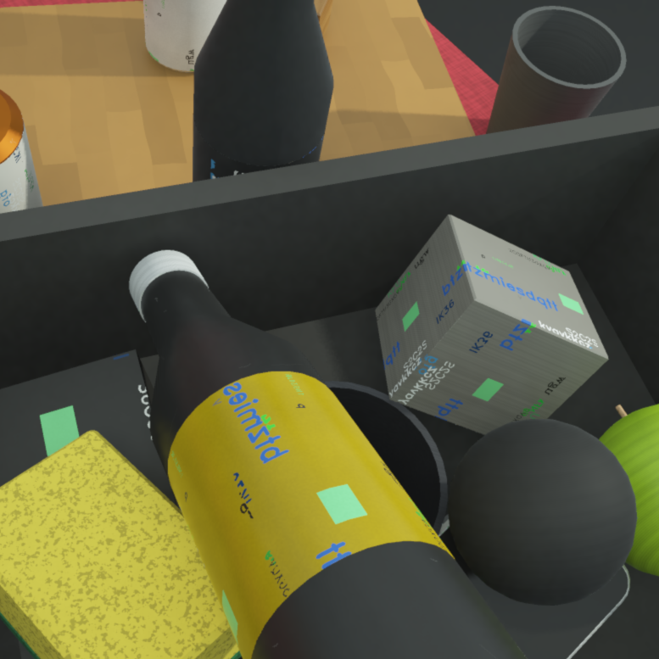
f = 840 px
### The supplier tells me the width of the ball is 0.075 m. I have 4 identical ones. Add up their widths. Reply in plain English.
It works out to 0.3 m.

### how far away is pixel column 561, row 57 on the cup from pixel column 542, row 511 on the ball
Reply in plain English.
Between pixel column 542, row 511 on the ball and pixel column 561, row 57 on the cup, the distance is 0.408 m.

